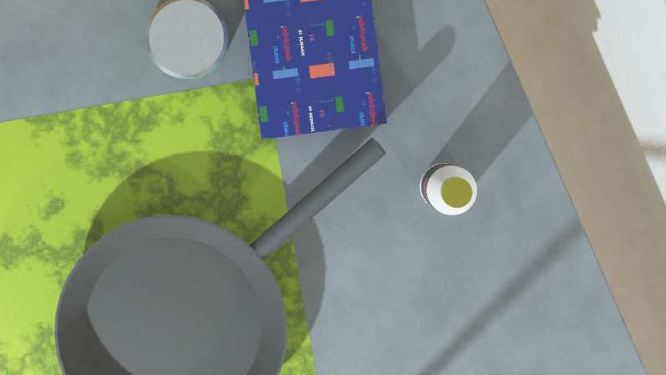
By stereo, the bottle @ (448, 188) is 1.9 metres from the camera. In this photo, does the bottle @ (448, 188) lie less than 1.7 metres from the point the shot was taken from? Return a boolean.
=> false
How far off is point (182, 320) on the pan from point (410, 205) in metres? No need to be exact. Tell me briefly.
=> Straight line: 0.3 metres.
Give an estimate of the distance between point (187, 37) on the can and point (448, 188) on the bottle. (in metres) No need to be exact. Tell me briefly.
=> 0.4 metres
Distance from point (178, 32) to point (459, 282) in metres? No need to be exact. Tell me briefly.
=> It comes to 0.5 metres.
